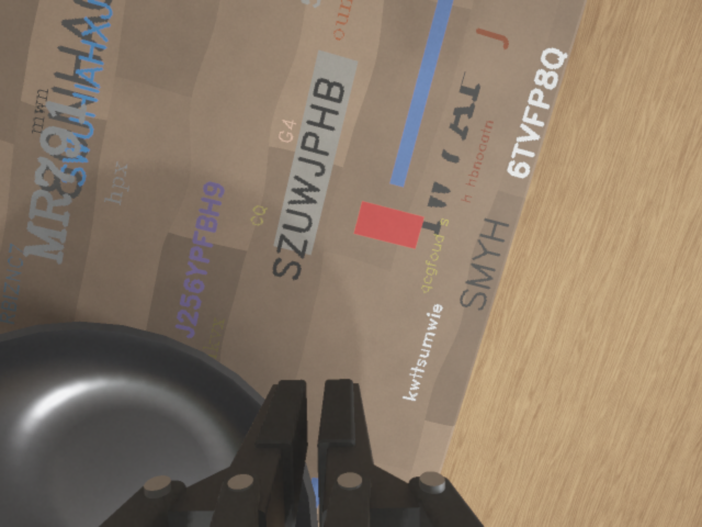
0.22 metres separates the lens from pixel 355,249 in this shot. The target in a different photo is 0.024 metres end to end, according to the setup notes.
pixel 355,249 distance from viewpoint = 0.22 metres
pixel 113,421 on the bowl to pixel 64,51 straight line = 0.172 metres
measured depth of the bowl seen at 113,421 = 0.223 metres
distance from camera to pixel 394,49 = 0.206 metres
